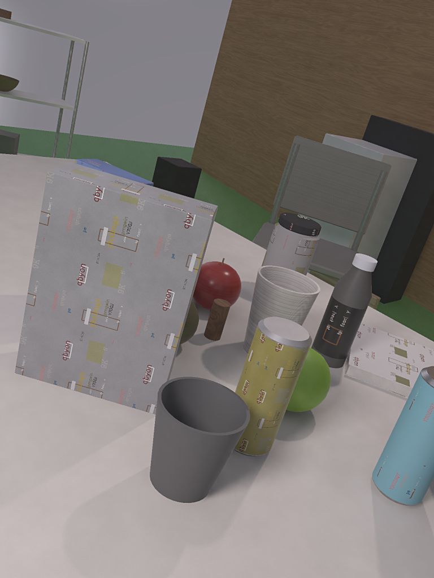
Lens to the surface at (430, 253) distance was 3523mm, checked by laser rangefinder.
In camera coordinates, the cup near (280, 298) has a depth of 708mm.
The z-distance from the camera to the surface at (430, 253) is 3523mm.
